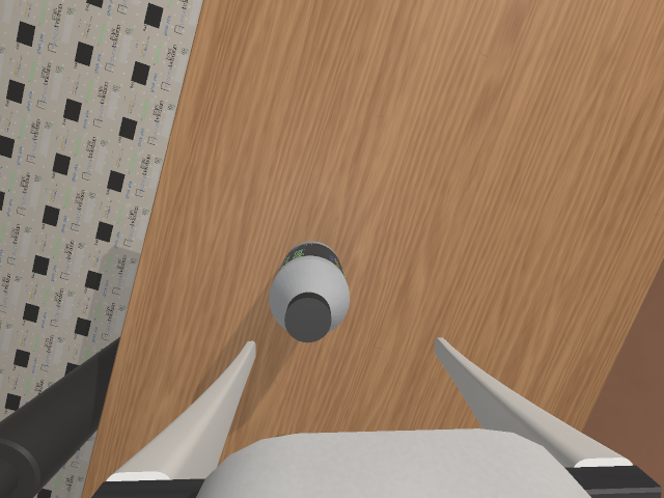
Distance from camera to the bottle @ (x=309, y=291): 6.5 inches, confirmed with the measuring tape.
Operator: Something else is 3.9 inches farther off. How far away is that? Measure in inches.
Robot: 10.4 inches
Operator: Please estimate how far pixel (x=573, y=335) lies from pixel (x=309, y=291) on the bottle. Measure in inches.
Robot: roughly 9.6 inches
